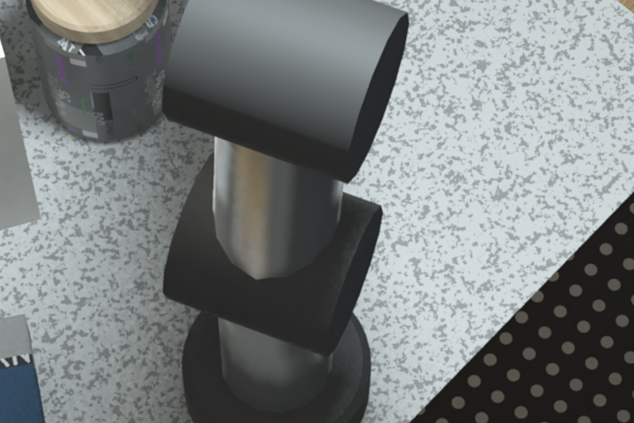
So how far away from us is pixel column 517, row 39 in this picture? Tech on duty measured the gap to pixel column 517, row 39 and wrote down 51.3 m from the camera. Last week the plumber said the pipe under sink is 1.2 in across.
51.3 m can't be right. It looks like about 51.3 in.

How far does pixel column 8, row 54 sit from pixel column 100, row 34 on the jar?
About 5.2 in.

